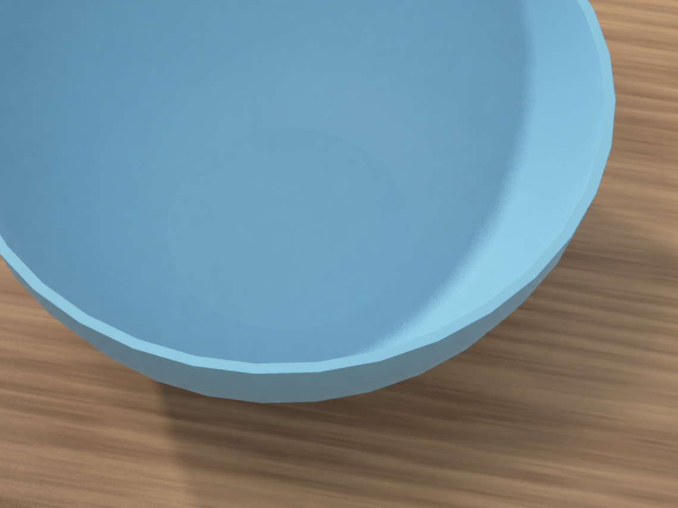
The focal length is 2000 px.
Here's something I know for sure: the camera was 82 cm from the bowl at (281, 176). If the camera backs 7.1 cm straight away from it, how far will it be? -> 89.1 cm.
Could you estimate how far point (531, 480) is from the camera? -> Around 75 cm.
